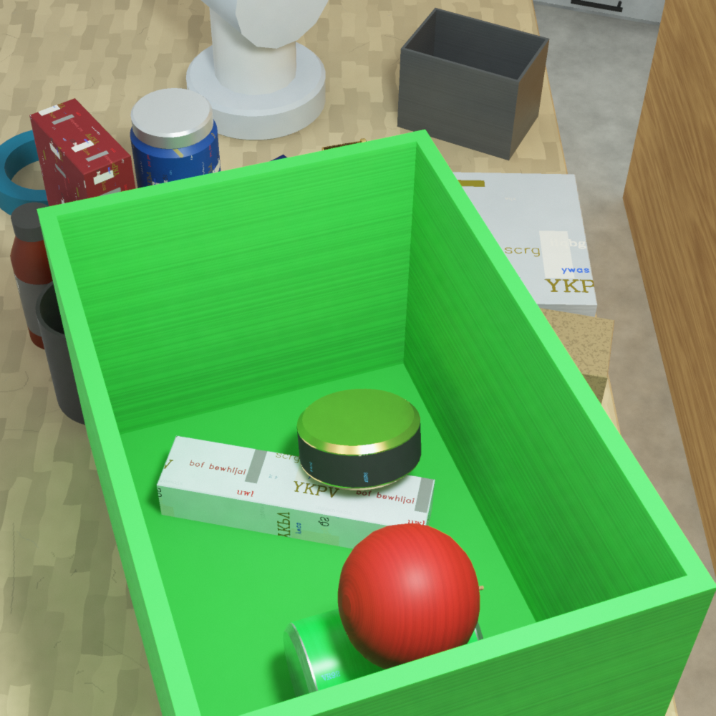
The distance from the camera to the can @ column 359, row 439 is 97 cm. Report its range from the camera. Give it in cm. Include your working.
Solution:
Distance from the camera ~ 97.0 cm (from the question)
There's nothing to calculate: the depth is 97.0 cm.
